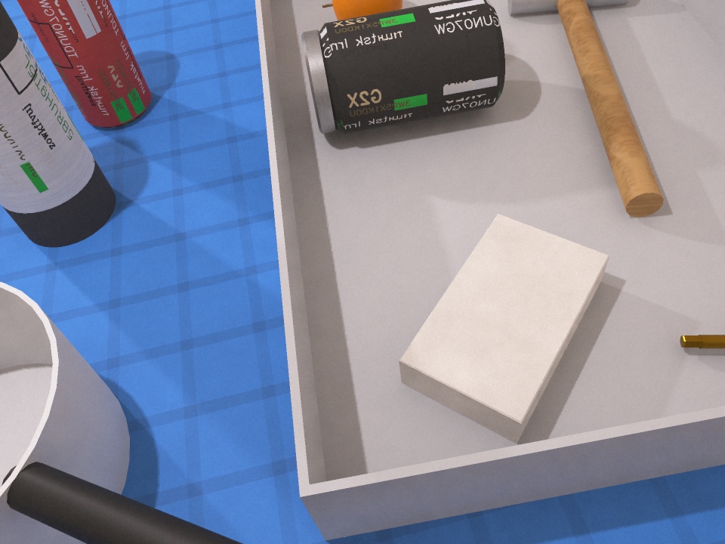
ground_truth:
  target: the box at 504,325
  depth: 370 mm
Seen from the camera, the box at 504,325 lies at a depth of 370 mm.
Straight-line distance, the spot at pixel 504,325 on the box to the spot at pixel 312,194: 198 mm.
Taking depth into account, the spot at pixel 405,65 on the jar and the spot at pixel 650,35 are 262 mm apart.
